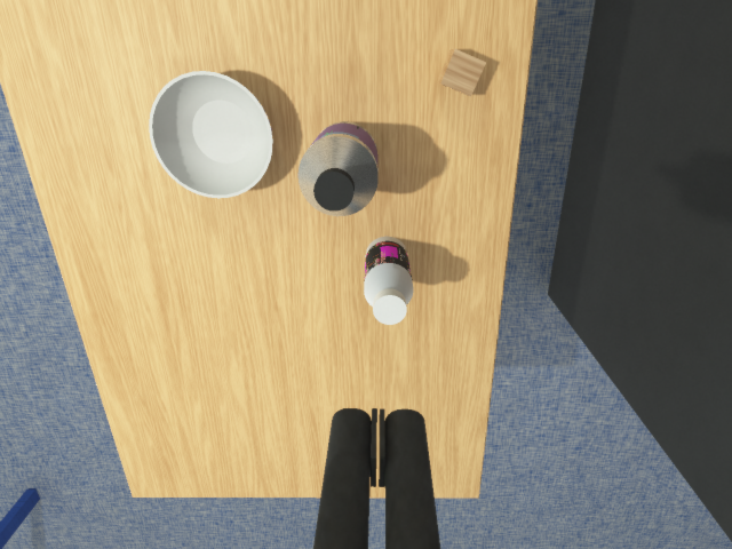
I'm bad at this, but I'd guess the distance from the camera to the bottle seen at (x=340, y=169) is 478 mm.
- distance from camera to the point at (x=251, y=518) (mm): 1703
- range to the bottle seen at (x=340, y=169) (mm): 348
